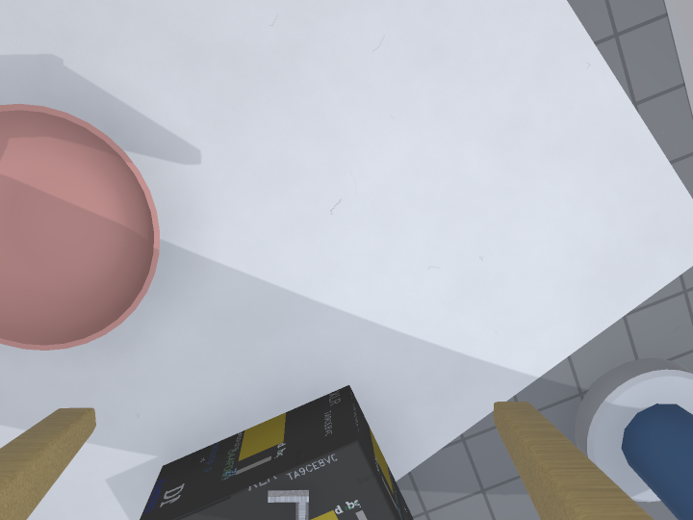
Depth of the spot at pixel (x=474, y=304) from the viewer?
36.9 centimetres
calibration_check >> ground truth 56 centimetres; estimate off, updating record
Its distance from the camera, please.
56 centimetres
